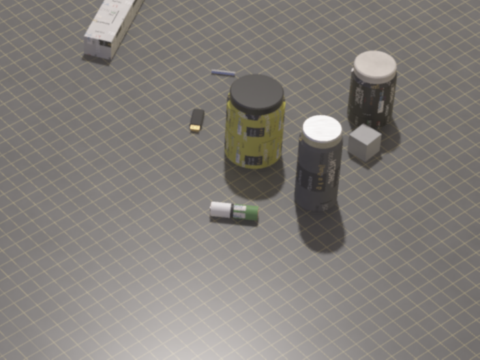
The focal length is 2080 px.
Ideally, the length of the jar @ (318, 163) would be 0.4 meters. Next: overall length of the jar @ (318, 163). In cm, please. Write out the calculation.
Distance ≈ 304.1 cm
Endpoints: (313, 211), (323, 115)
Size in the image = √((323 − 313)² + (211 − 115)²) = 97 px
Actual size = distance × size in the image ÷ focal length = 304.1 × 97 ÷ 2080 = 14.2 cm
